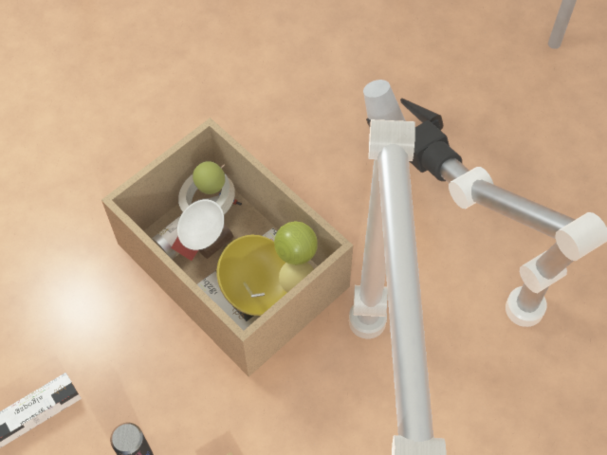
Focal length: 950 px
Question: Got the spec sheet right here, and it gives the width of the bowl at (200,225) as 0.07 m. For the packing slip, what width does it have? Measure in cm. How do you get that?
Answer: Physical span = 7.0 cm, as given
Answer: 7.0 cm
